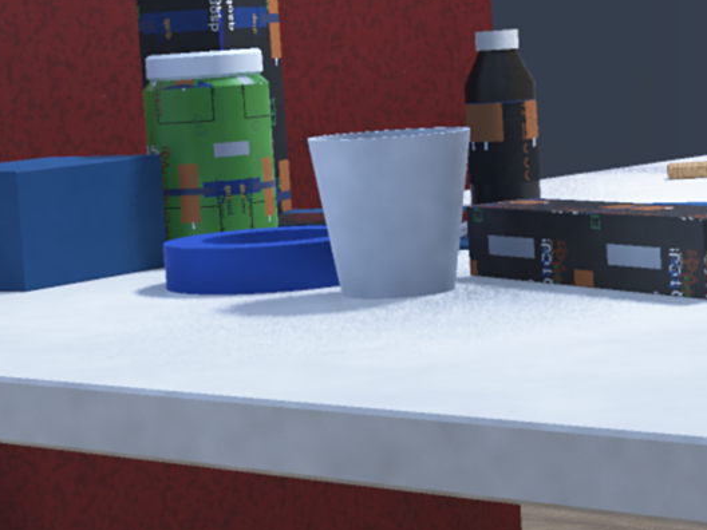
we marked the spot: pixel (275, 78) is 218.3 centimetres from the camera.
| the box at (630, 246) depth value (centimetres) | 138.8 |
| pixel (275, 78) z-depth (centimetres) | 218.3 |
